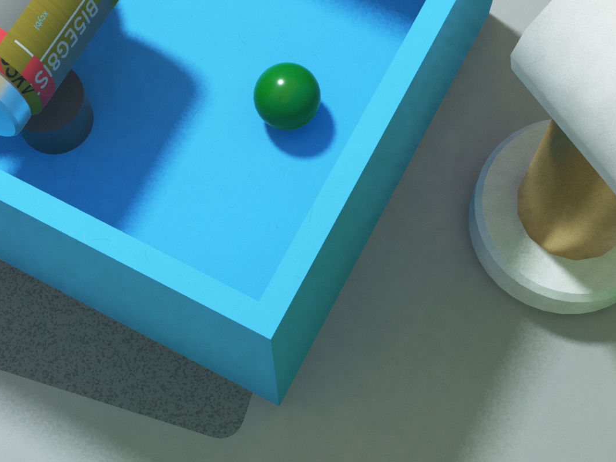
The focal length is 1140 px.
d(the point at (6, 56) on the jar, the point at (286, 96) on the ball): 0.175m
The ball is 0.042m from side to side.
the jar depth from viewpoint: 0.619m
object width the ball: 0.042m
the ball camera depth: 0.707m
